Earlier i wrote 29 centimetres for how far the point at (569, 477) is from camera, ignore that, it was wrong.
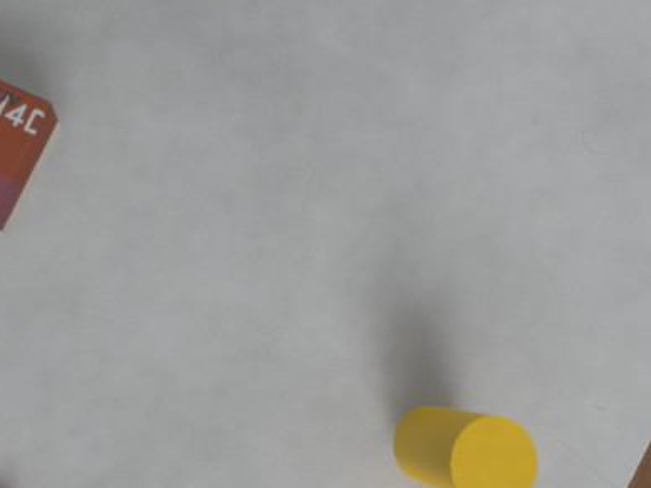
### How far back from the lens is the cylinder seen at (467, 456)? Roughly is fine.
23 centimetres

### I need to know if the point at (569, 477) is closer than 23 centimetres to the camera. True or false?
false

